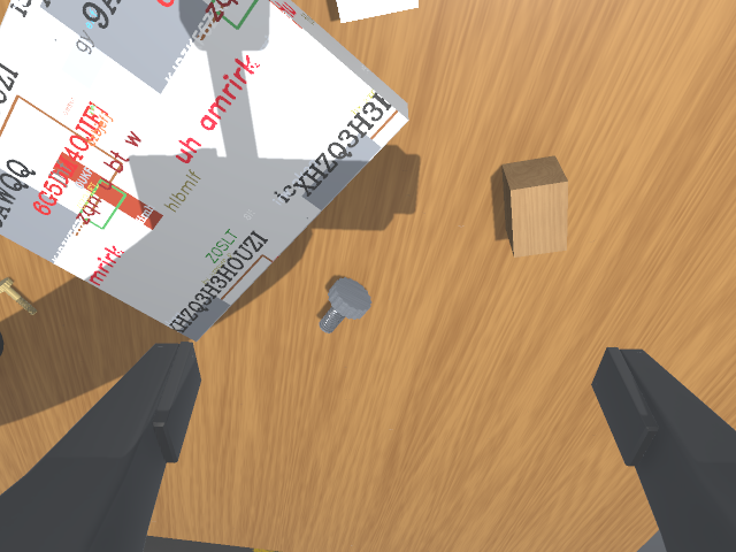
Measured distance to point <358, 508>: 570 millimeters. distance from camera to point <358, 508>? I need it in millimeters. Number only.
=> 570
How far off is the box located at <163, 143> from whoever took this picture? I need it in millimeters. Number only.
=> 296
